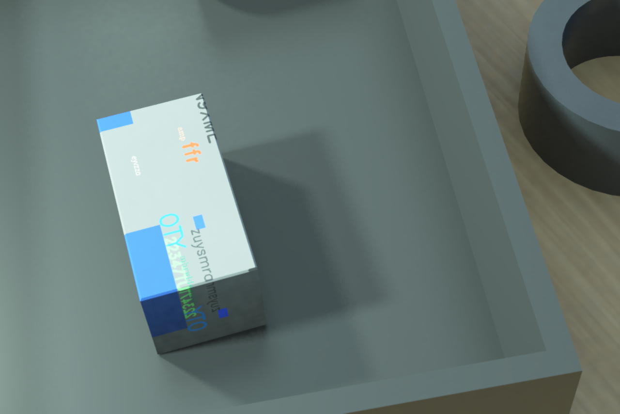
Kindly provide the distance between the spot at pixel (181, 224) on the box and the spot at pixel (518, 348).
about 15.3 centimetres
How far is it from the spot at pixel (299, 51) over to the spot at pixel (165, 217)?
about 15.8 centimetres
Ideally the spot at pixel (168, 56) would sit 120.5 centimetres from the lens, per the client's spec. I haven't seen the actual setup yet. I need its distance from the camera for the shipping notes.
about 63.3 centimetres
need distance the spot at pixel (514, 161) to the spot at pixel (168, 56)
about 19.4 centimetres
